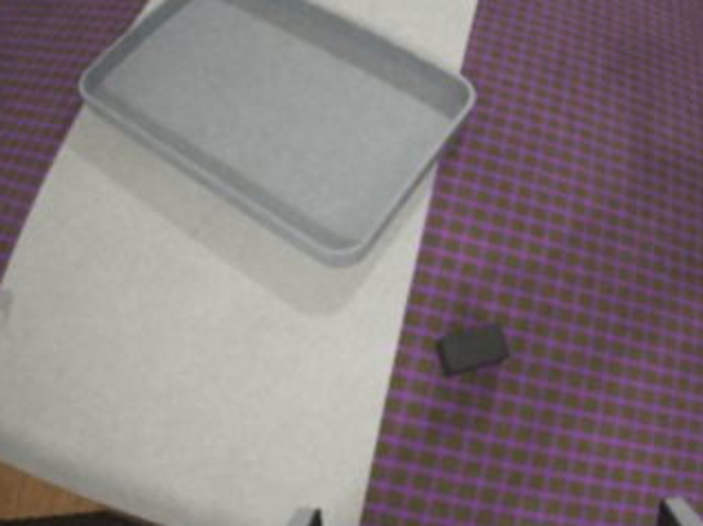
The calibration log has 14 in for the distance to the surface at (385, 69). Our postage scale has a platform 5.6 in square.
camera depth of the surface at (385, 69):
14 in
